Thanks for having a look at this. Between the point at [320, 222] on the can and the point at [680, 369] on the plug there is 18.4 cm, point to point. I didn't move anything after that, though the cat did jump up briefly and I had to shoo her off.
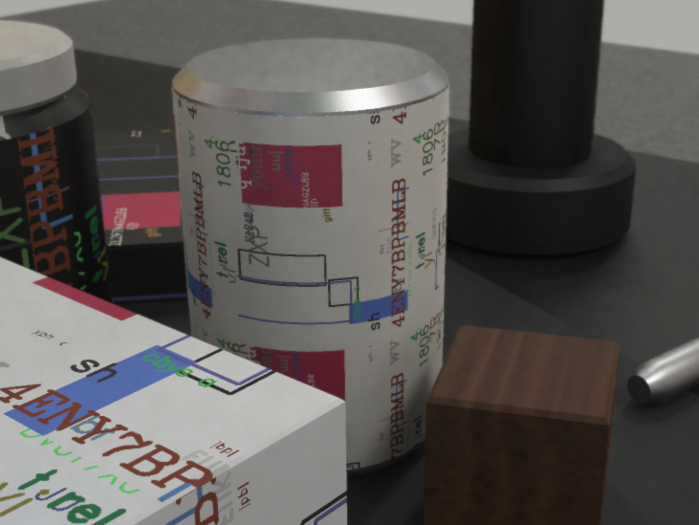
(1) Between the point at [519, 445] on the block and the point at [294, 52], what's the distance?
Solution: 17.1 cm
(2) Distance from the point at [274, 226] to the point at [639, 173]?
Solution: 45.5 cm
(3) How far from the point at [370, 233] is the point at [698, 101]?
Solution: 527.9 cm
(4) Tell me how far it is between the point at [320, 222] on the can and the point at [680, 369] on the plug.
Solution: 18.4 cm
